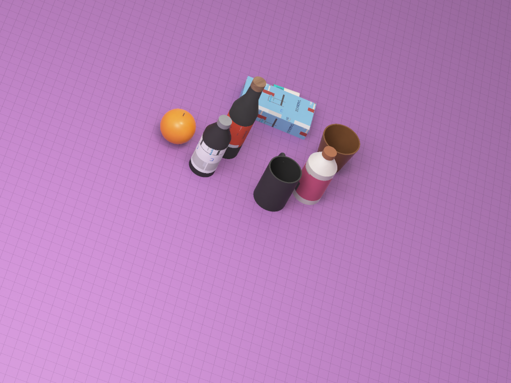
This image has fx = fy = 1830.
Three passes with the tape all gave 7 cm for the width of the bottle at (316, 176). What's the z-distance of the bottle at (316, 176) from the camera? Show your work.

Actual size = 7.0 cm (from the question)
Edges: (303, 167), (329, 182)
Size in pixels = sqrt((329 - 303)^2 + (182 - 167)^2) = 30 px
Depth = focal length * actual size / size in pixels = 1830 * 7.0 / 30 = 427.0 cm
